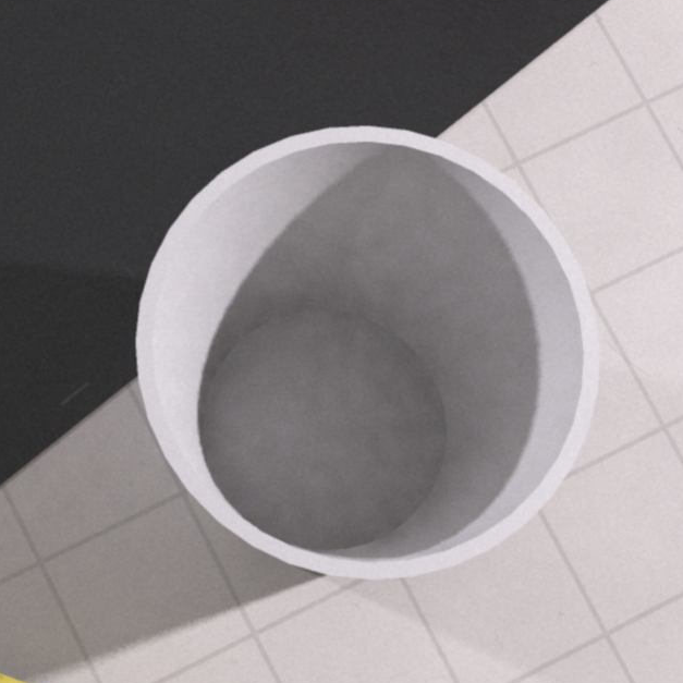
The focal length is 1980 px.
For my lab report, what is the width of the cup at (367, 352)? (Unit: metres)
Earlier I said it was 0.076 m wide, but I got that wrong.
0.085 m
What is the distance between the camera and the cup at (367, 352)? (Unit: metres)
0.44 m
